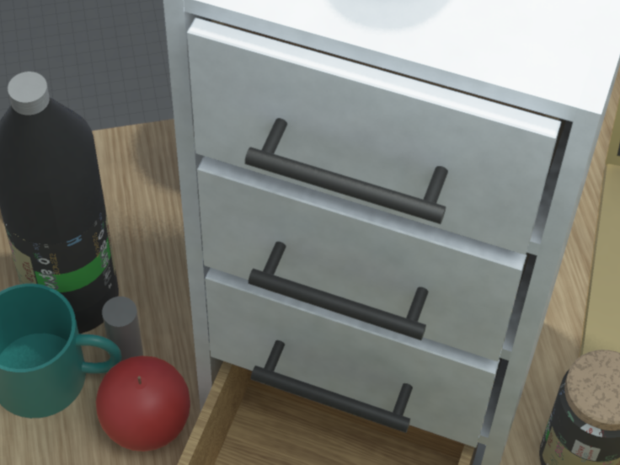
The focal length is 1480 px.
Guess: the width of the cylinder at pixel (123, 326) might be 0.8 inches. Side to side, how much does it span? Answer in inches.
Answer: 1.1 inches
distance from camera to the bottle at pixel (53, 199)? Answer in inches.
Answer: 46.6 inches
